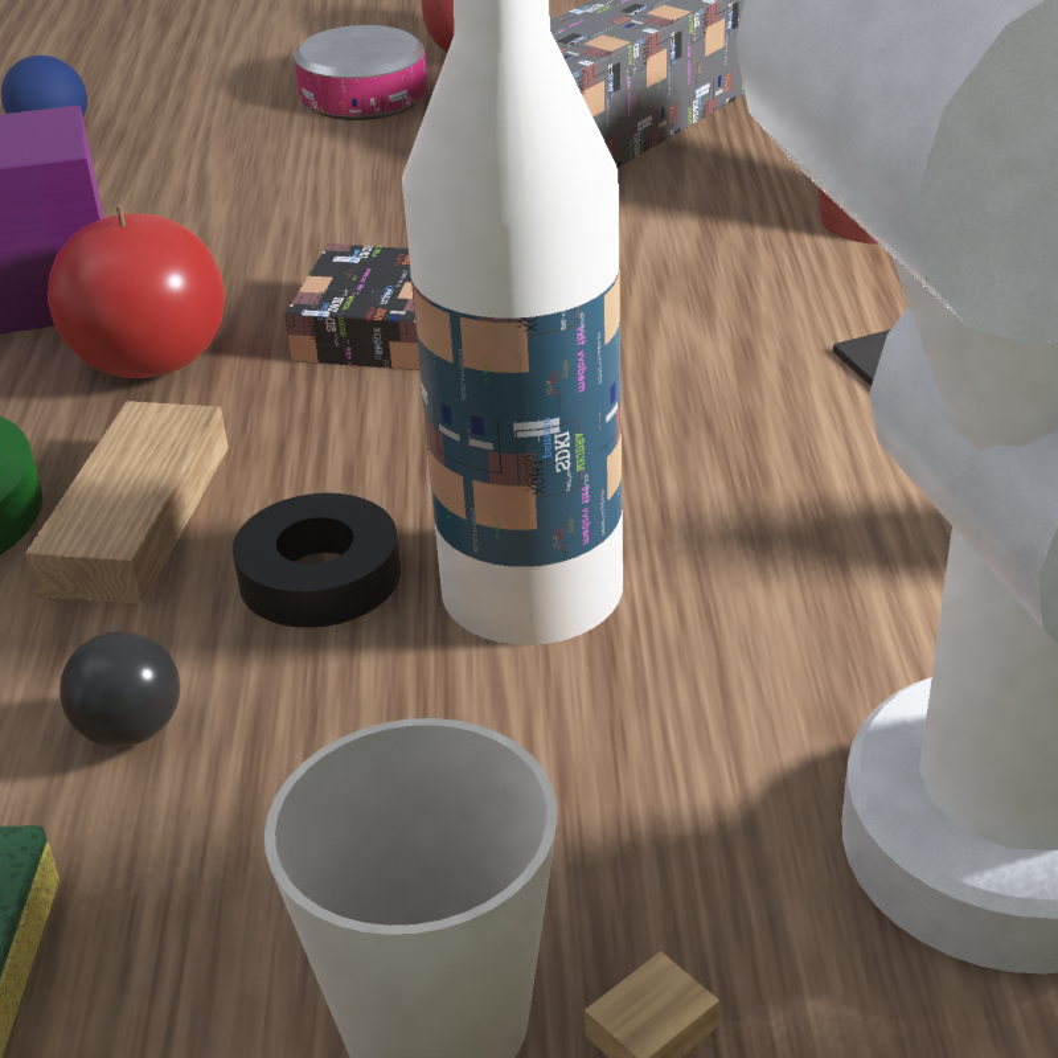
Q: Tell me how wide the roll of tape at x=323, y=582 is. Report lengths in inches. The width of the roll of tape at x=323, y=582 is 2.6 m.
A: It looks closer to 2.6 inches, so I'd double-check that 2.6 m.
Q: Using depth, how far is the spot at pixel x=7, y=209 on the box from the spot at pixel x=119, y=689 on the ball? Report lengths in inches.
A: 13.5 inches
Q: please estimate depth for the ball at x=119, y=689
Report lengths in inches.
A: 23.5 inches
